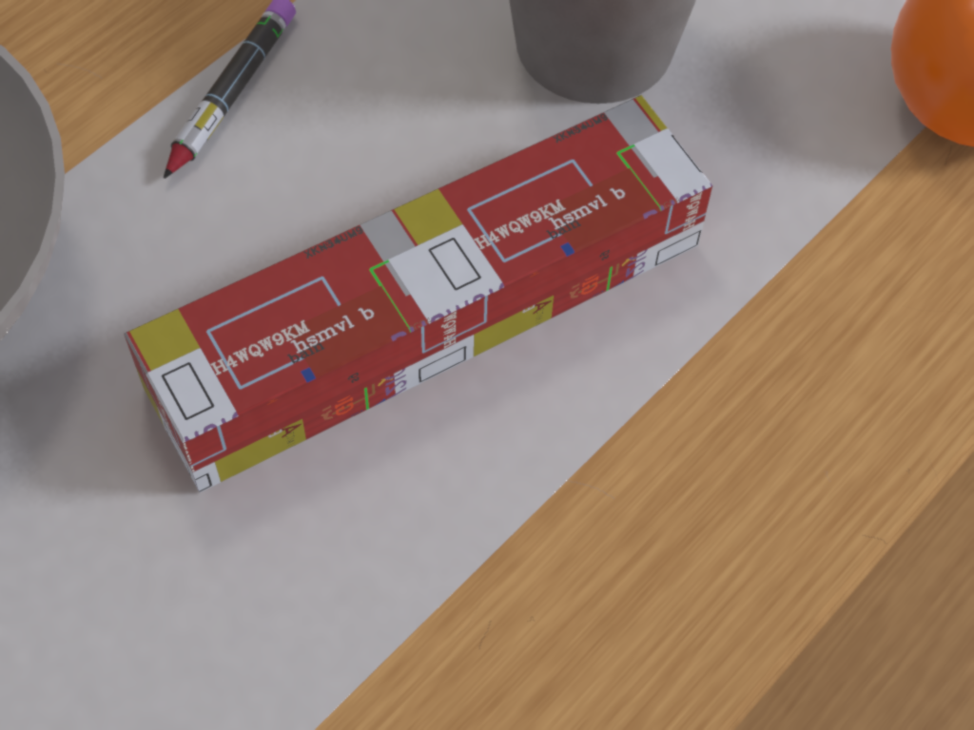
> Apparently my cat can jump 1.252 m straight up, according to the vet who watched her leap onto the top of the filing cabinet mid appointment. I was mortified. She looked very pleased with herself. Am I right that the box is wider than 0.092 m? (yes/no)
No.
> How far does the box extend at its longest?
0.203 m.
